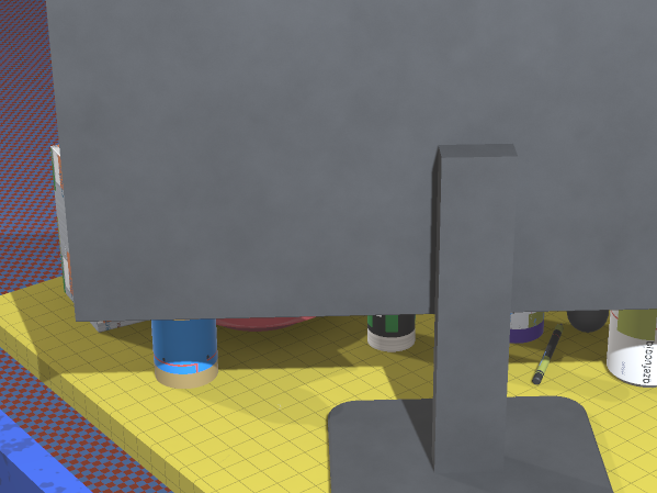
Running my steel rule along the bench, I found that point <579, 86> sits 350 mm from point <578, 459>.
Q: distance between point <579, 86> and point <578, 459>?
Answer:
350 mm
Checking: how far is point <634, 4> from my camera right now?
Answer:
about 1200 mm
